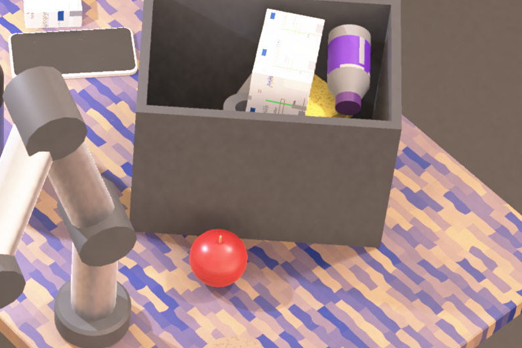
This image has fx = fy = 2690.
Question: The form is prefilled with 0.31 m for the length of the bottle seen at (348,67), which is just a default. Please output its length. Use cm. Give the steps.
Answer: Depth ≈ 312.4 cm
Opposite edges: (348, 115), (349, 24)
Apparent size = √((349 − 348)² + (115 − 24)²) = 91 px
Actual size = depth × apparent size / focal length = 312.4 × 91 / 2690 = 10.6 cm
